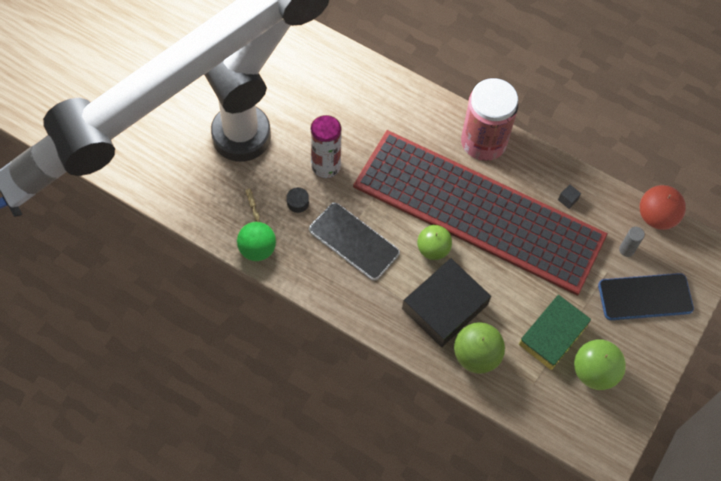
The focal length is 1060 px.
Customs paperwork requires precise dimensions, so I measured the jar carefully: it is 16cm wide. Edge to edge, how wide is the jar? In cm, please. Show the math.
Actual size ≈ 16.0 cm (given)
There's nothing to calculate: the width is 16.0 cm.
